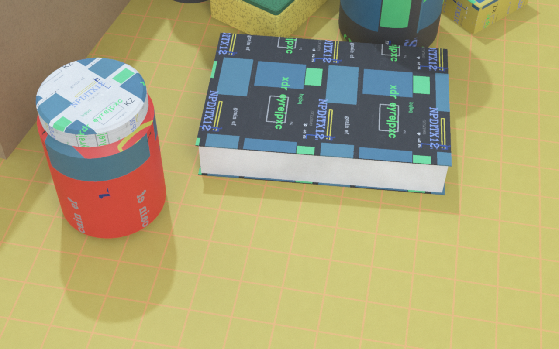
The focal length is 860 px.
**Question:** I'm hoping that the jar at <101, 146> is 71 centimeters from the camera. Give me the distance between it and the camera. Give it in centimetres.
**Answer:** 52.9 cm.

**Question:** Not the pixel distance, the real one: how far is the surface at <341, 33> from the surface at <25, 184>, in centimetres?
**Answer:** 28.7 cm.

